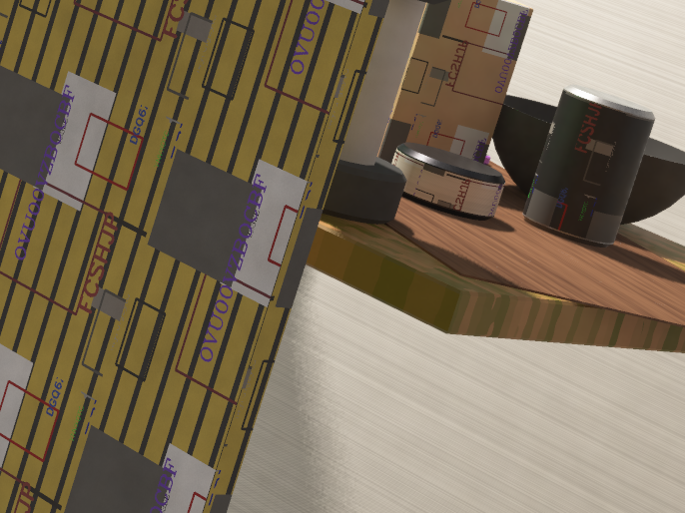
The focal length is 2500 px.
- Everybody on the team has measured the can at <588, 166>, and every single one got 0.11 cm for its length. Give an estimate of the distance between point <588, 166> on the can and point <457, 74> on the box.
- About 0.17 m.
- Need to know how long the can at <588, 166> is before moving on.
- About 0.11 m, going by the photo. Is 0.11 cm a typo?
